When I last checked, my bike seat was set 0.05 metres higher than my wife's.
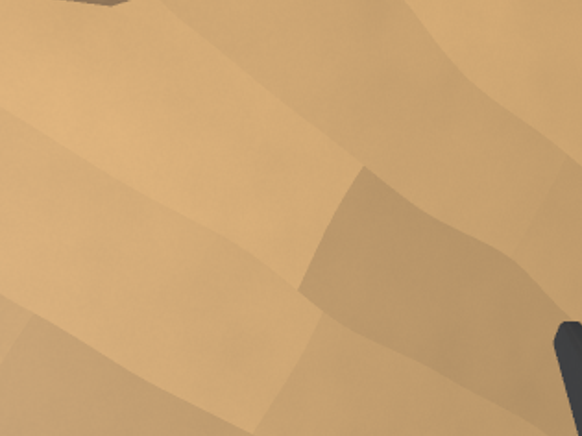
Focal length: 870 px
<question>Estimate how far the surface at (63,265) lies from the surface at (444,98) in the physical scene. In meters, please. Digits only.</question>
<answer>0.107</answer>
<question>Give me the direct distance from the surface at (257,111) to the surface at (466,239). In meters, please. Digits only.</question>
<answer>0.072</answer>
